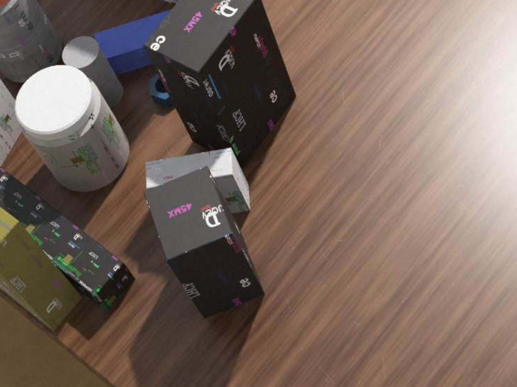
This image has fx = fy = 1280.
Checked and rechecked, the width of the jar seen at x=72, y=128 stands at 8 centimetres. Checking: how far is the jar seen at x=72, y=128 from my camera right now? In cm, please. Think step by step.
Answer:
Real size ≈ 8.0 cm (from the question)
Edges: (36, 152), (107, 105)
Size in the image = √((107 - 36)² + (152 - 105)²) = 85 px
Depth = focal length · real size / size in the image = 1280 · 8.0 / 85 = 120.5 cm
